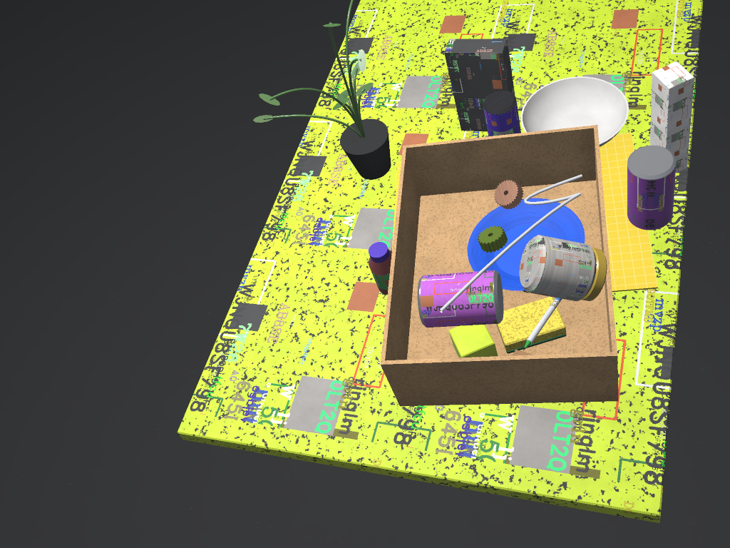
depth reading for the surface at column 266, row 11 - 343.2 cm
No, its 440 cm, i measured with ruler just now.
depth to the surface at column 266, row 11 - 440 cm
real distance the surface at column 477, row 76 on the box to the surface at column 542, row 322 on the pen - 58.1 cm
